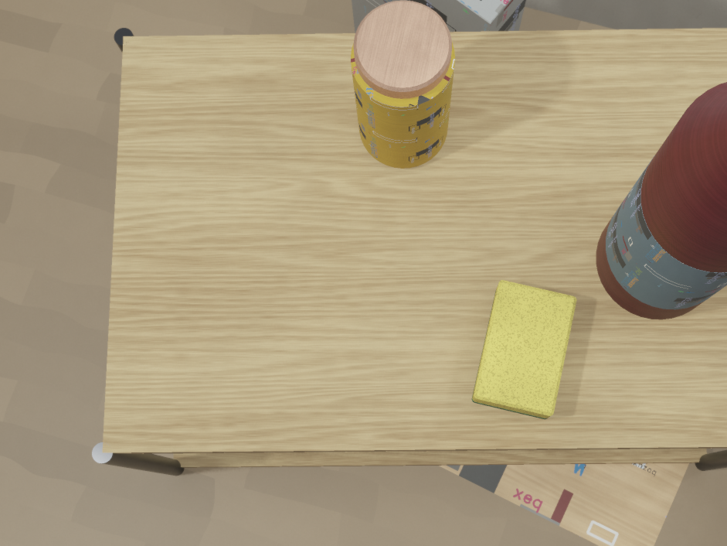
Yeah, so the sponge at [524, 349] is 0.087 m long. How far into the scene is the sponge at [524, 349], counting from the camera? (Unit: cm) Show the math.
Actual size = 8.7 cm (as stated)
Endpoints: (511, 411), (538, 288)
Apparent size = sqrt((538 - 511)^2 + (411 - 288)^2) = 126 px
Focal length: about 1080 px
Depth = focal length * actual size / apparent size = 1080 * 8.7 / 126 = 74.6 cm
